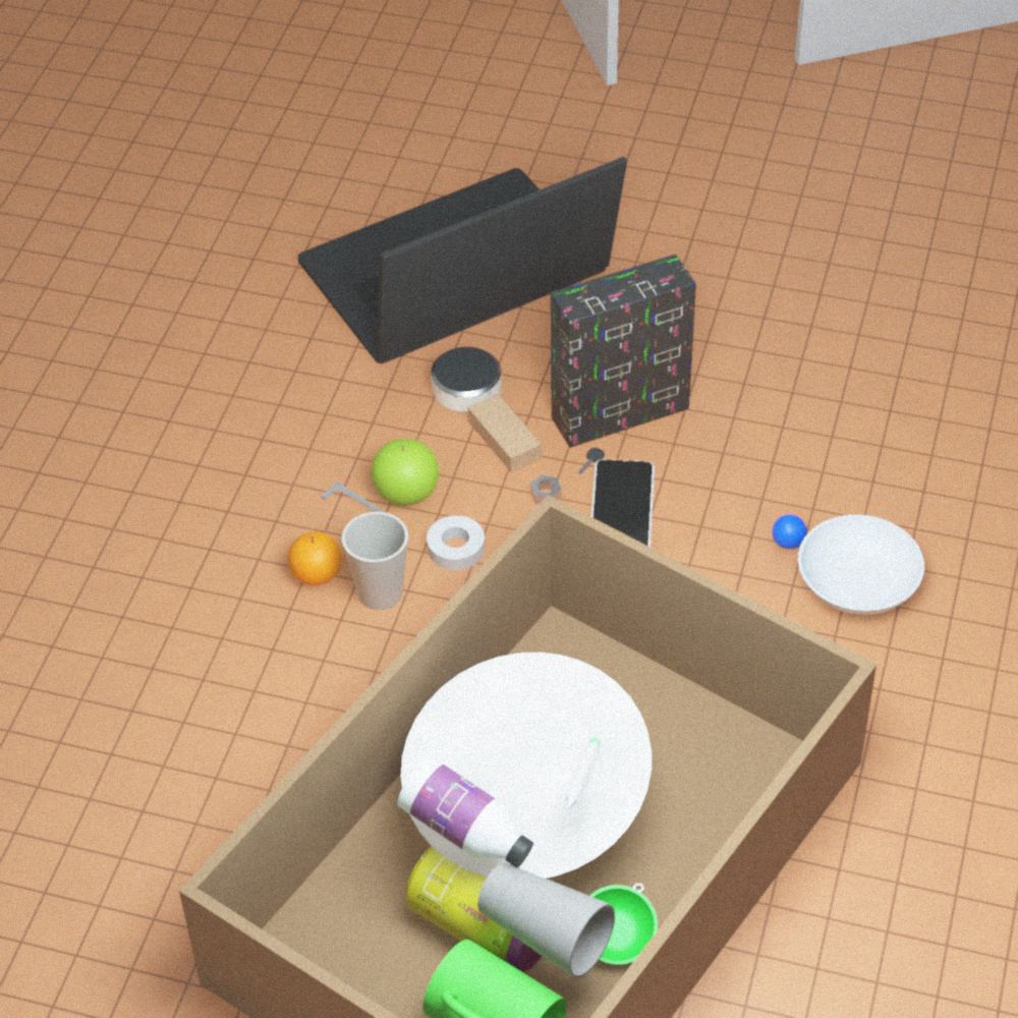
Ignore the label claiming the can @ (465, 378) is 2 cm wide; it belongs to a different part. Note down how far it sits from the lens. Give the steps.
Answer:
Real span ≈ 8.3 cm
Endpoints: (432, 379), (501, 379)
Span in the image = 501 − 432 = 69 px
Focal length ≈ 2360 px
Distance from the camera = focal length × real span ÷ span in the image = 2360 × 8.3 ÷ 69 = 283.9 cm
